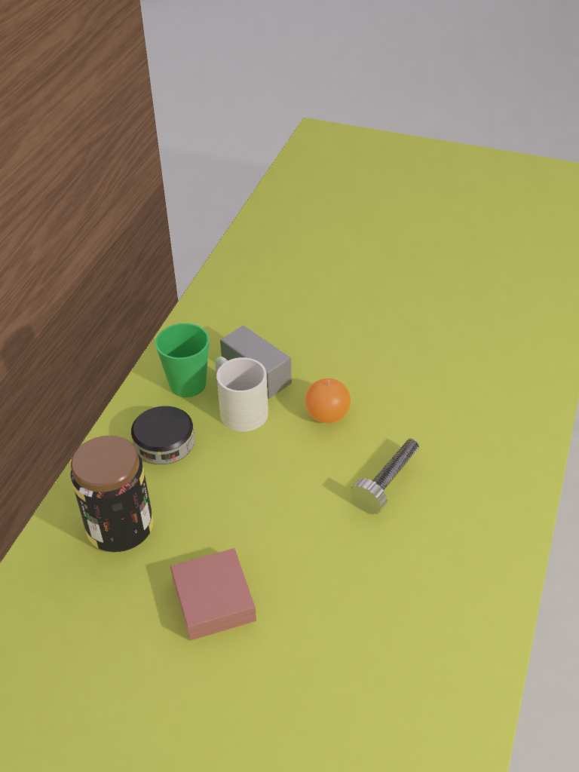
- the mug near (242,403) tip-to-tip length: 103 mm
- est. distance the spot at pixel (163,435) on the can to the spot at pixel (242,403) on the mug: 116 mm
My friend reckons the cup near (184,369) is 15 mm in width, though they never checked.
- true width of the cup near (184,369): 66 mm
